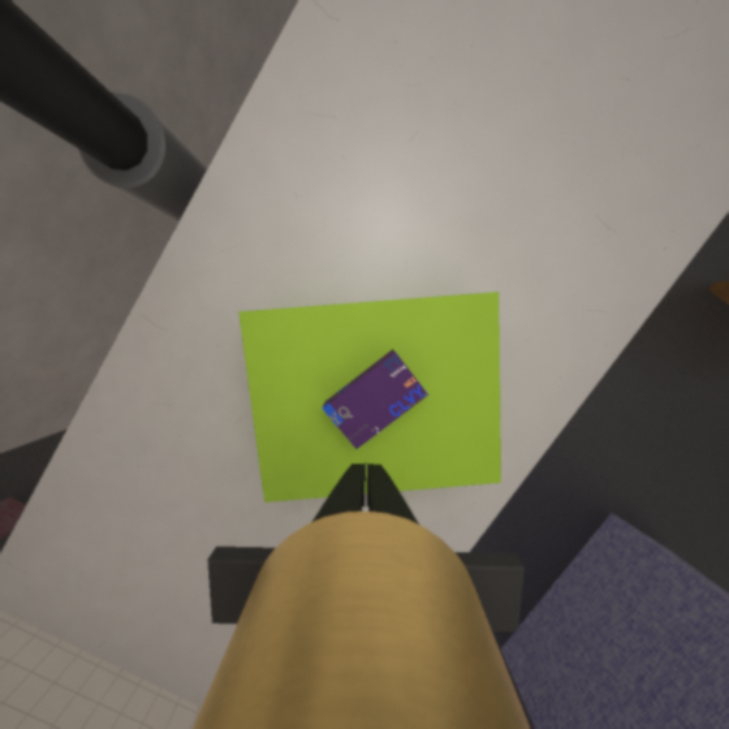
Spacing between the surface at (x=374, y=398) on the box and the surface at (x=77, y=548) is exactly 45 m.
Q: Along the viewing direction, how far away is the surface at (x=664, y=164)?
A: 33.3 cm.
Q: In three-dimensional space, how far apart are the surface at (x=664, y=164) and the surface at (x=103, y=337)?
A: 98.1 cm.
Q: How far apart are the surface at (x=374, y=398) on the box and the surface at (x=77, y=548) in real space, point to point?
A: That 45 m doesn't fit this picture. I'd estimate 45 cm.
